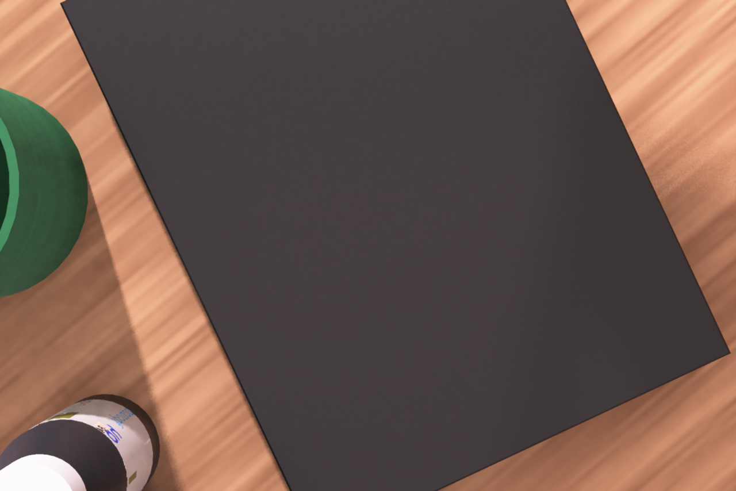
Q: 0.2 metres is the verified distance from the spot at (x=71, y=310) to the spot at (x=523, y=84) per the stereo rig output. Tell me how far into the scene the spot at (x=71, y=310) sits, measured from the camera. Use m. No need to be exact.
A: The camera is separated from the spot at (x=71, y=310) by 0.46 metres.
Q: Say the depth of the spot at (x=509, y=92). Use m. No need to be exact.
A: The spot at (x=509, y=92) is at a depth of 0.42 metres.
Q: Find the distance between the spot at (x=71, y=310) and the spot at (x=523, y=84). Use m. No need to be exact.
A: From the spot at (x=71, y=310) to the spot at (x=523, y=84) it is 0.2 metres.
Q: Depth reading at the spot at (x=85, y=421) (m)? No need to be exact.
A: The camera sees the spot at (x=85, y=421) at a depth of 0.4 metres.
